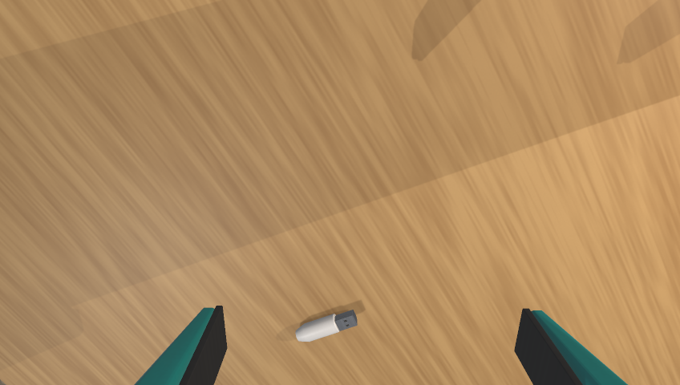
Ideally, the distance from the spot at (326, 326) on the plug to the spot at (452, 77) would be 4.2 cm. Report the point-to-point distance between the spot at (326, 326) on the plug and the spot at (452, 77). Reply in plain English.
The distance from the spot at (326, 326) on the plug to the spot at (452, 77) is 16 cm.

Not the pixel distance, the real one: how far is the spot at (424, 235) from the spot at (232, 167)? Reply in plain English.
In the real scene, the spot at (424, 235) and the spot at (232, 167) are separated by 11.6 cm, point to point.

